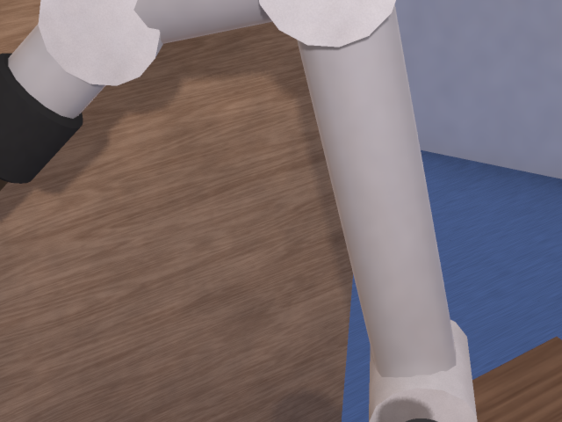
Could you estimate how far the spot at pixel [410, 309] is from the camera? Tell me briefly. The depth of the spot at pixel [410, 309] is 53.7 cm.
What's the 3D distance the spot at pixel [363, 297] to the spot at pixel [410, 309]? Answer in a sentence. A straight line from the spot at pixel [363, 297] to the spot at pixel [410, 309] would be 3.1 cm long.
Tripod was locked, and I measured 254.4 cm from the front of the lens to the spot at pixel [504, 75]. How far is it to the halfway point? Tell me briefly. That would be 127.2 cm.
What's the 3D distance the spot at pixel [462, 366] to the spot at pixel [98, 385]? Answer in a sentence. A straight line from the spot at pixel [462, 366] to the spot at pixel [98, 385] would be 50.1 cm long.
